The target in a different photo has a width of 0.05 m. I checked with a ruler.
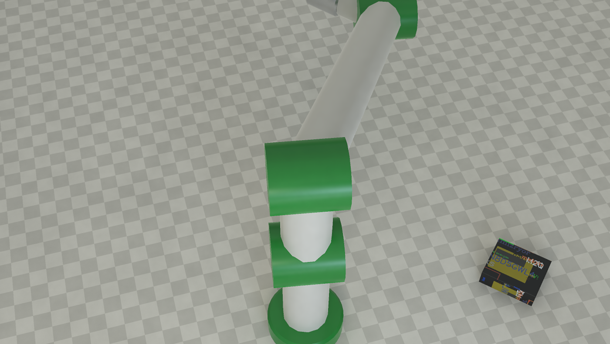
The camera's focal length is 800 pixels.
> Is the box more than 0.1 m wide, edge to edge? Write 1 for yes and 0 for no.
0
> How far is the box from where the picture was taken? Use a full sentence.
The z-distance from the camera to the box is 1.2 m.
